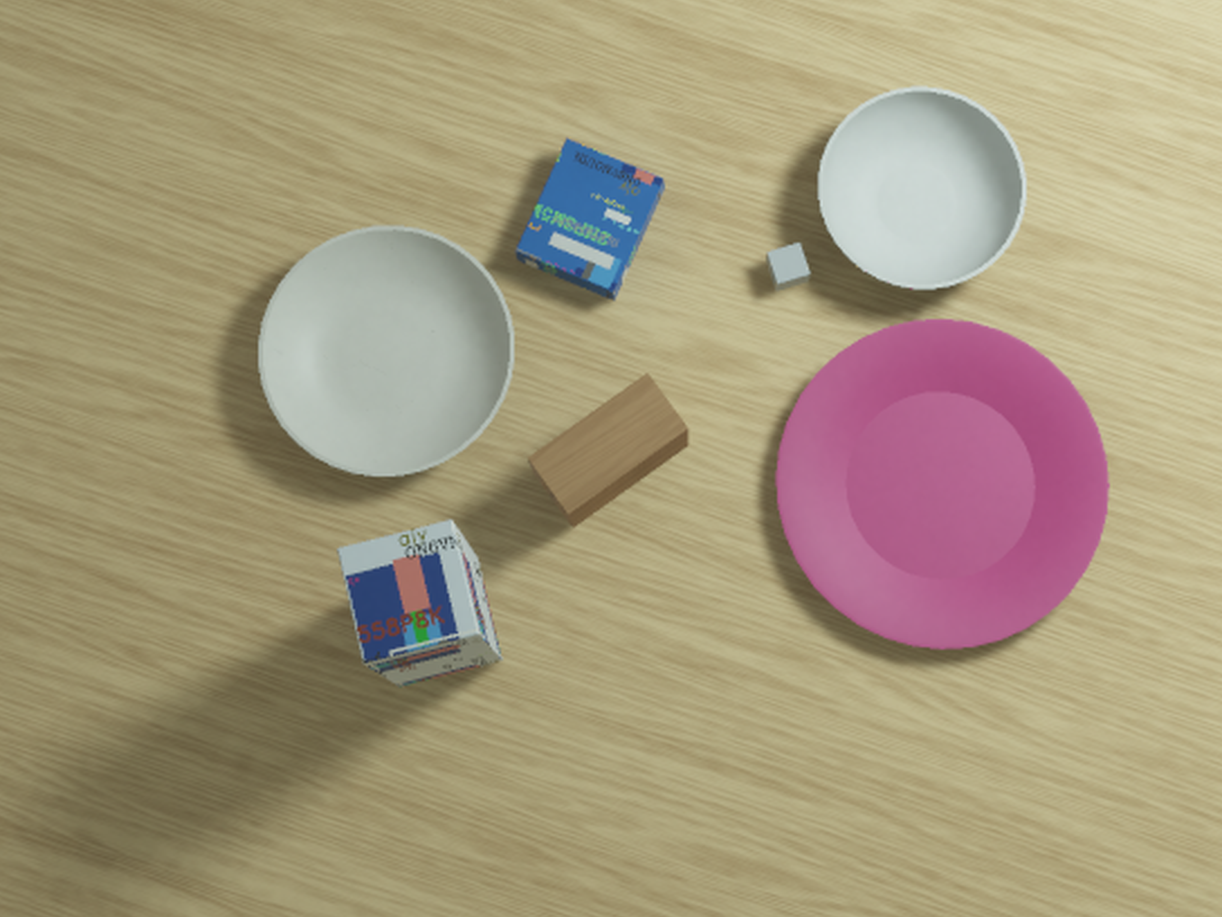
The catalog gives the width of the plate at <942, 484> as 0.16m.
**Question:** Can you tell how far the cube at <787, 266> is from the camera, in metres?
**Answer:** about 1.23m

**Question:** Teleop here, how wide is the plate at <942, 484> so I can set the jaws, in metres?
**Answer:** 0.16m

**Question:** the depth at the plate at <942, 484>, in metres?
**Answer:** about 1.23m

